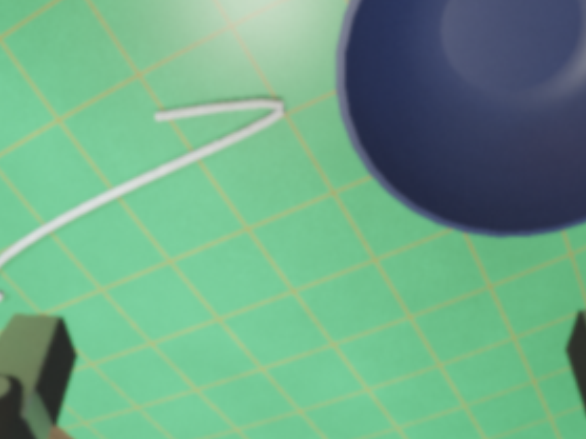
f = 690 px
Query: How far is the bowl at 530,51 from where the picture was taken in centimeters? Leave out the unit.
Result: 24.8
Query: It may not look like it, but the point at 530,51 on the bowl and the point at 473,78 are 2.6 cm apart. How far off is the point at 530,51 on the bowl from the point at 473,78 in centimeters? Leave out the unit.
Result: 2.6
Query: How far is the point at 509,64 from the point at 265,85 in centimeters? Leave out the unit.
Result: 10
